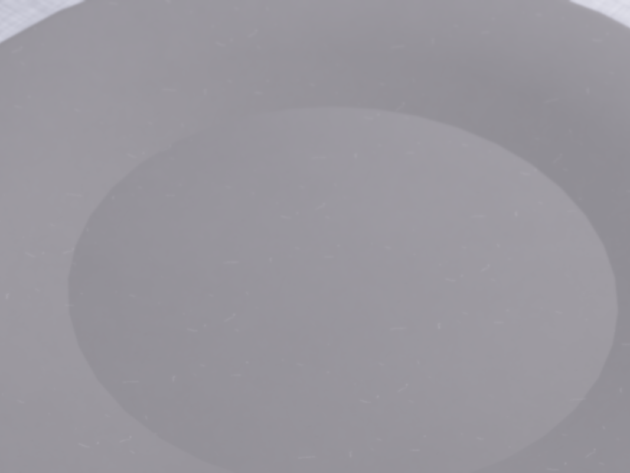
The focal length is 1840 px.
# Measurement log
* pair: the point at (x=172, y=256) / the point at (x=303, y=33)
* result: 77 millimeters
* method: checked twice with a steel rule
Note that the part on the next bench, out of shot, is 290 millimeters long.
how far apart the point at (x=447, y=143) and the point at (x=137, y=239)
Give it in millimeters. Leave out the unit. 76
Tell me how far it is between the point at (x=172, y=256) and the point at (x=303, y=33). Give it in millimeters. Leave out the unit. 77
